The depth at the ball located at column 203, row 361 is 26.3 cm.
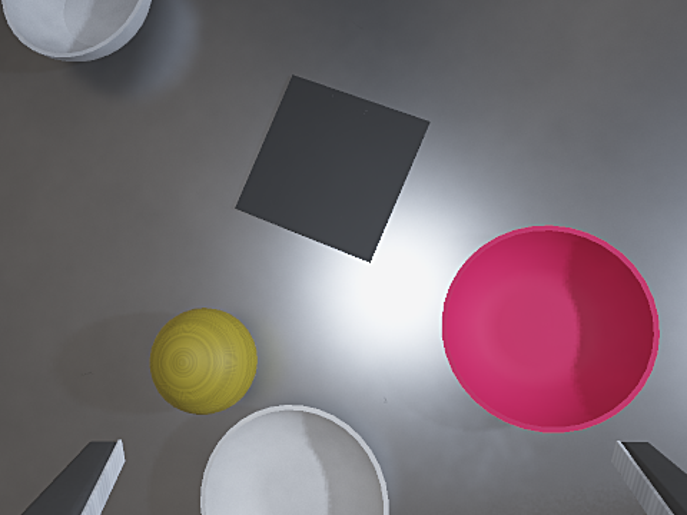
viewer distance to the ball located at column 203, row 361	26.3 cm
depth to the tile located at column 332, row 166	32 cm
